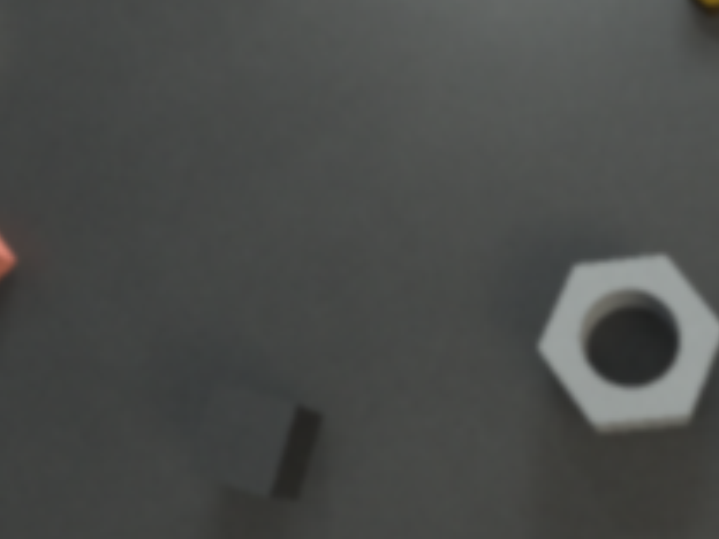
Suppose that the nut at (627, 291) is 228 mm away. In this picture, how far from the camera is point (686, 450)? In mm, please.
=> 231 mm
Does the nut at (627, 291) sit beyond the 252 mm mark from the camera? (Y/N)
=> N
